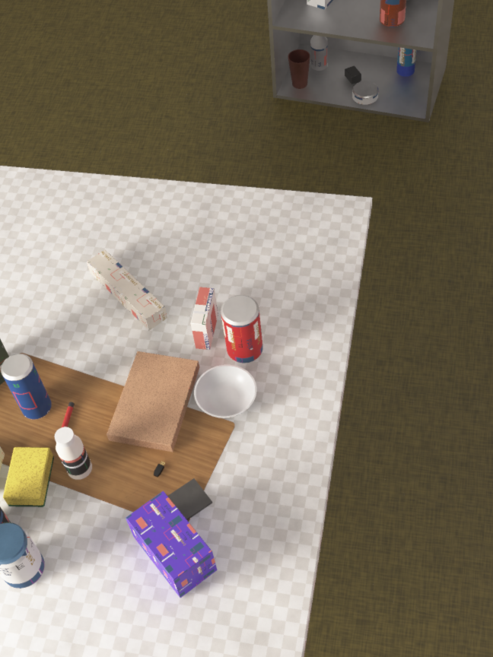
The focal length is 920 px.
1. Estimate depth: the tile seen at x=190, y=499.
~150cm
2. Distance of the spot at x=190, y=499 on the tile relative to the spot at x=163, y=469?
~8cm
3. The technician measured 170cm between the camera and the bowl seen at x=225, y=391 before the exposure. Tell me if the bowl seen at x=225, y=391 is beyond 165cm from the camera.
yes
